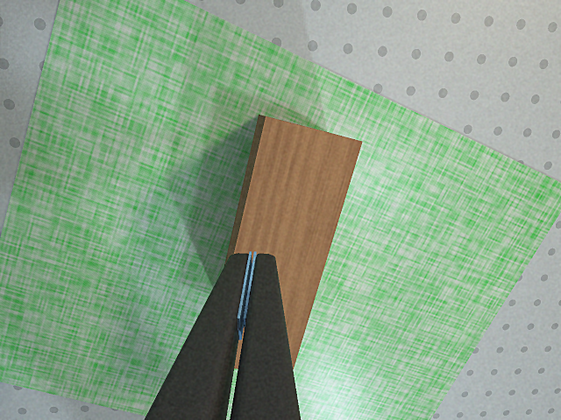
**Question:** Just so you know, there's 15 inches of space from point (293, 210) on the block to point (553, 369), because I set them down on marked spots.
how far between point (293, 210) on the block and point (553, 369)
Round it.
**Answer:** 15 inches

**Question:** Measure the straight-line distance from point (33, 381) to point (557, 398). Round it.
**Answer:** ~21 inches

